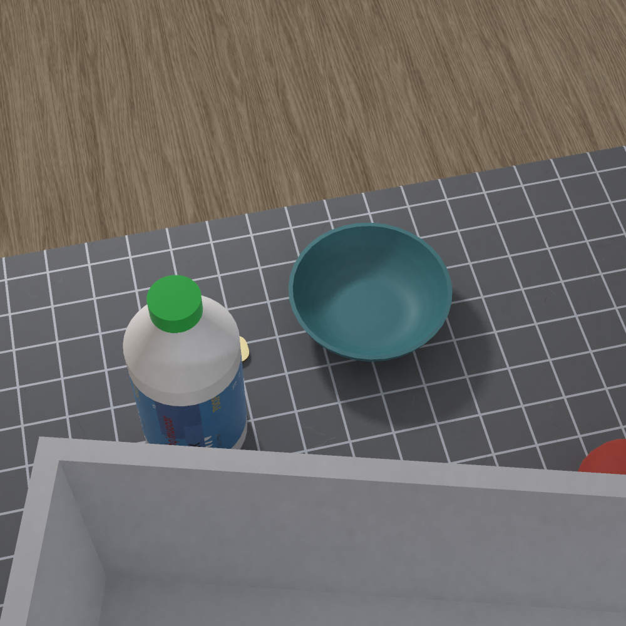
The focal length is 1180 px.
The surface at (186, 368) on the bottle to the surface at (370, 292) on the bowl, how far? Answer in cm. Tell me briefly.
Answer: Roughly 20.8 centimetres.
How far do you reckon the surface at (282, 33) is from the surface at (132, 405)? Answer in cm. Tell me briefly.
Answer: About 147.8 centimetres, straight-line.
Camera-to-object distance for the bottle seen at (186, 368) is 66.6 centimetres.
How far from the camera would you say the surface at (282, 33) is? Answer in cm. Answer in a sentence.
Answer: That's 215.2 centimetres.
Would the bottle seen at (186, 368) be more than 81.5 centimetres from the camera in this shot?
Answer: no
